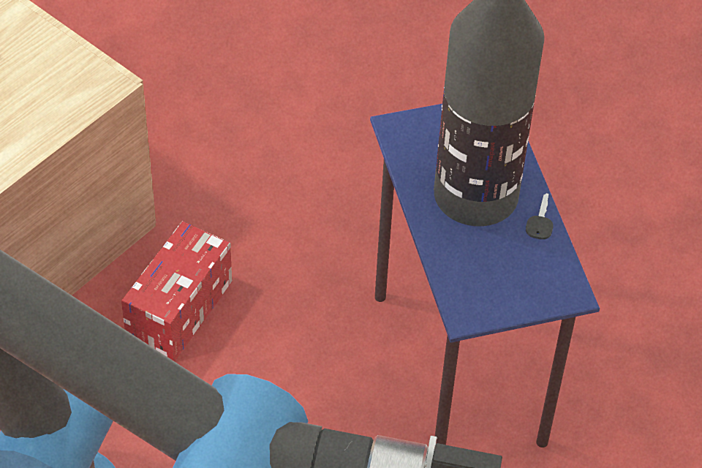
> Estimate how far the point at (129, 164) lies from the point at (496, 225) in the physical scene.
around 0.5 m
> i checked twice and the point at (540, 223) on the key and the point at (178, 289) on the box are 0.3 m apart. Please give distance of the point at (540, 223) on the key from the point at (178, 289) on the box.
0.3 m
